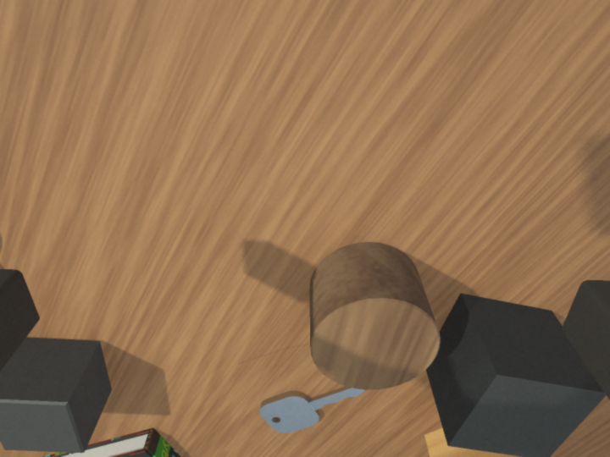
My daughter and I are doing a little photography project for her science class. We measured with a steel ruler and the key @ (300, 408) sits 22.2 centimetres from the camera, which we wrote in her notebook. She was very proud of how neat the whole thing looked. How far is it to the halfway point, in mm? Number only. 111
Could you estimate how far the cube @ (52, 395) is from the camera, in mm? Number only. 175
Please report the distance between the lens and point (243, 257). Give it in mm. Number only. 177
